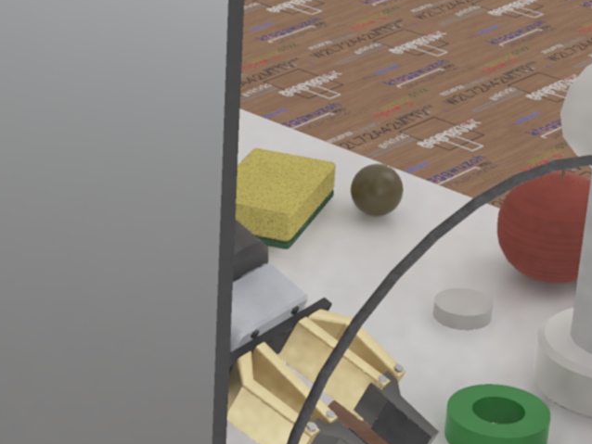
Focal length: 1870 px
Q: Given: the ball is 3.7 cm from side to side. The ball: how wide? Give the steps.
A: Physical size = 3.7 cm (your figure)
No estimate is needed, so the answer is 3.7 cm.
